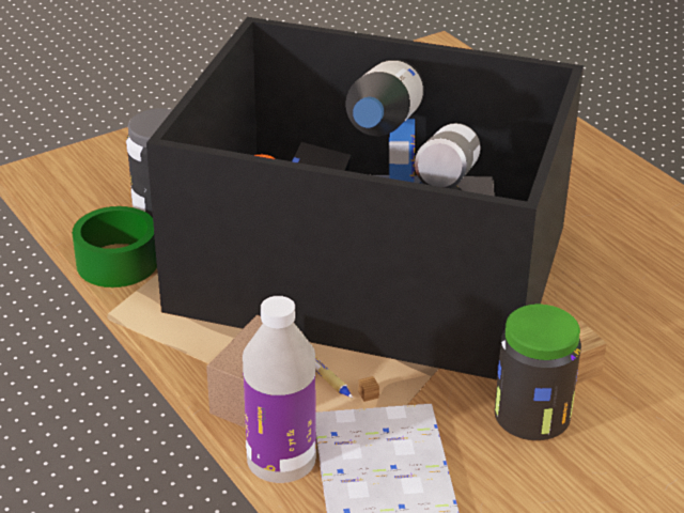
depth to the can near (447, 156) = 1.38 meters
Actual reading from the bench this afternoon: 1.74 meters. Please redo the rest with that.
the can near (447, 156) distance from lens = 1.74 meters
